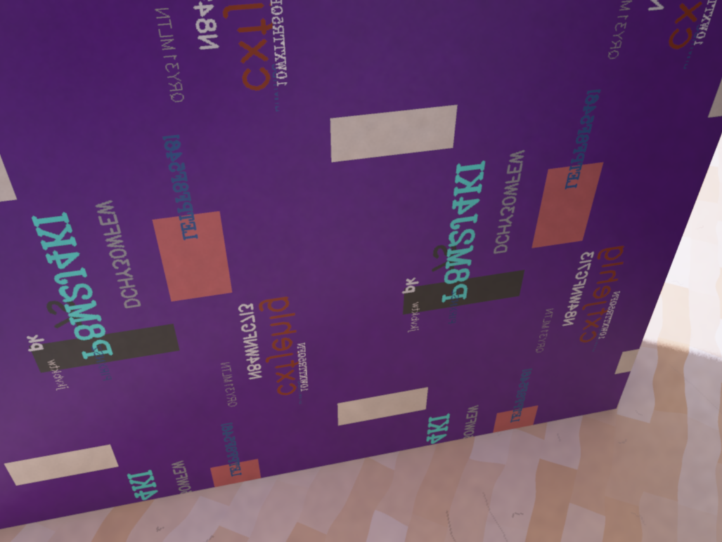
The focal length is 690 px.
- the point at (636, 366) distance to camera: 33.6 cm
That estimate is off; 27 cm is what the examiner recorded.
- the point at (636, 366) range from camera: 27 cm
